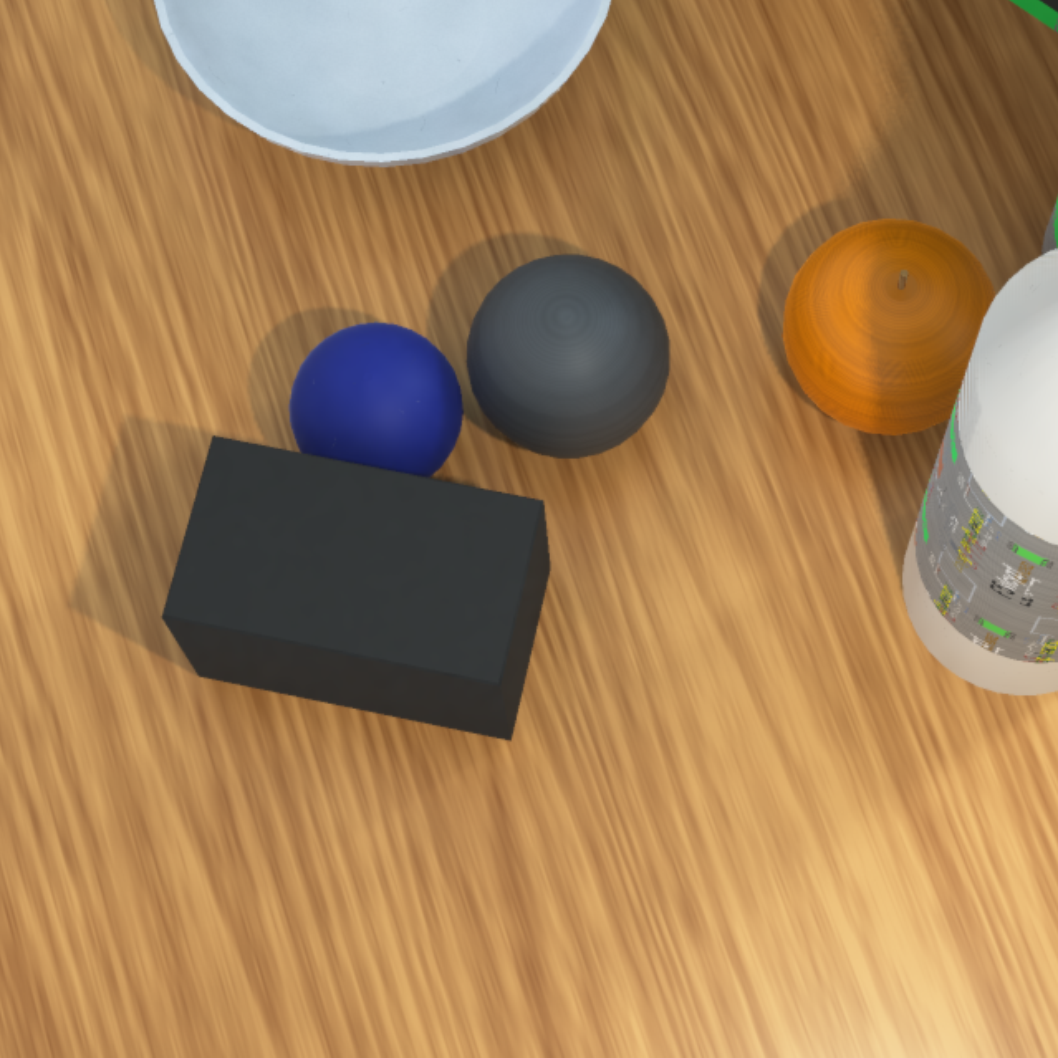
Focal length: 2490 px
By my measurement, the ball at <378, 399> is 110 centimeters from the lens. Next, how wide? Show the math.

Distance from the camera: about 110.0 cm (as stated)
Endpoints: (295, 378), (463, 411)
Apparent size = sqrt((463 - 295)^2 + (411 - 378)^2) = 171 px
Actual size = distance from the camera * apparent size / focal length = 110.0 * 171 / 2490 = 7.6 cm
